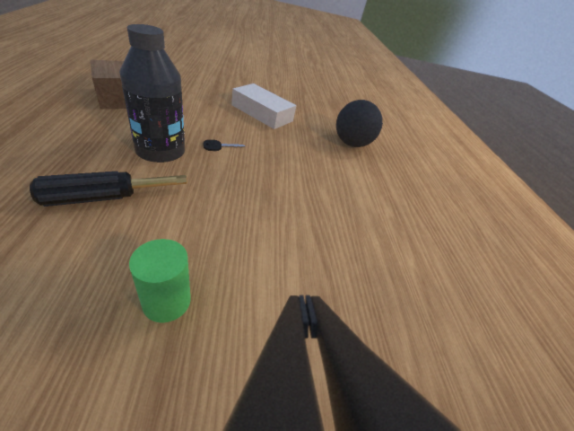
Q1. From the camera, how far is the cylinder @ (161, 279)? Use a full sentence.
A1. The depth of the cylinder @ (161, 279) is 17.1cm.

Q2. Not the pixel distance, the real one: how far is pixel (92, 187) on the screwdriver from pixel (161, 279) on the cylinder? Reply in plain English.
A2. Straight-line distance, pixel (92, 187) on the screwdriver to pixel (161, 279) on the cylinder: 14.3cm.

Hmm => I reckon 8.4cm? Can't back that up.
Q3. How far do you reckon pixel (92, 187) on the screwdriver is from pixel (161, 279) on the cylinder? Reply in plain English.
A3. Straight-line distance, pixel (92, 187) on the screwdriver to pixel (161, 279) on the cylinder: 14.3cm.

